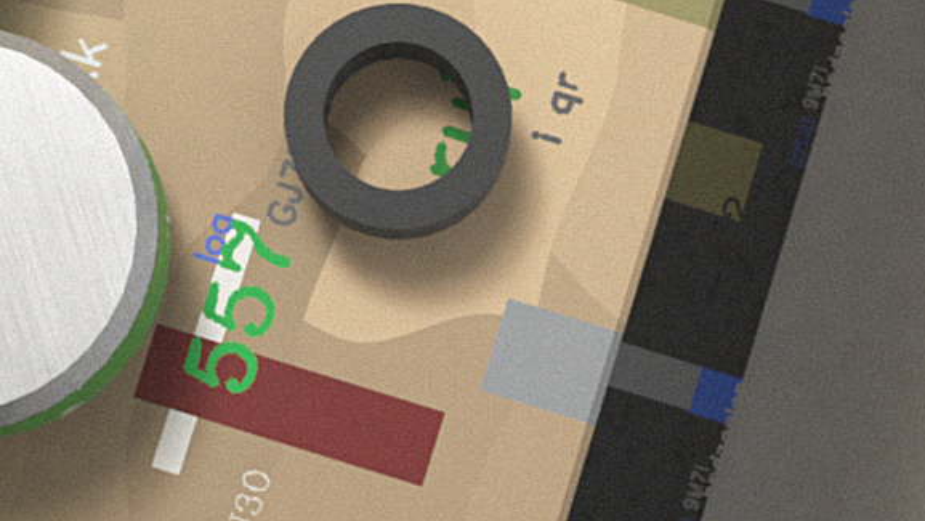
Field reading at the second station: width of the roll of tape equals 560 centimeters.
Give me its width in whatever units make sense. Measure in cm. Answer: About 4.8 centimeters, going by the photo. Is 560 centimeters a typo?
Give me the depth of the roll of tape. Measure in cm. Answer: 53.7 centimeters
